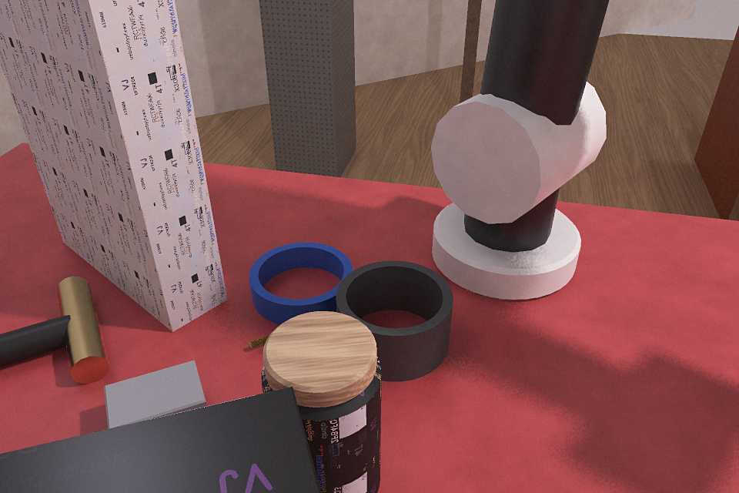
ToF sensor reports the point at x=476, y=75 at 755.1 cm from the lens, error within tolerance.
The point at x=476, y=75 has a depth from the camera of 755.1 cm.
